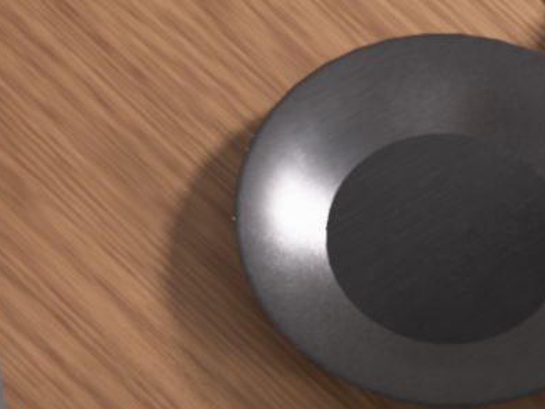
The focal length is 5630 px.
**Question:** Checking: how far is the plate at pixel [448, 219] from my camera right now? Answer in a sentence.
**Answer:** In camera coordinates, the plate at pixel [448, 219] has a depth of 2.36 m.

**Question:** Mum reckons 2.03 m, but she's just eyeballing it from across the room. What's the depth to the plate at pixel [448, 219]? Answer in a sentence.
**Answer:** Relative to the camera, the plate at pixel [448, 219] sits at a depth of 2.36 m.

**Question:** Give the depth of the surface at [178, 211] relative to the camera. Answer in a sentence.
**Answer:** The distance between the lens and the surface at [178, 211] is 2.36 m.

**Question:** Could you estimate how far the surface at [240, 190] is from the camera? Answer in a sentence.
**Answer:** The depth at the surface at [240, 190] is 2.34 m.

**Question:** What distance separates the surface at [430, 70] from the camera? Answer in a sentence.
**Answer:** Relative to the camera, the surface at [430, 70] sits at a depth of 2.38 m.

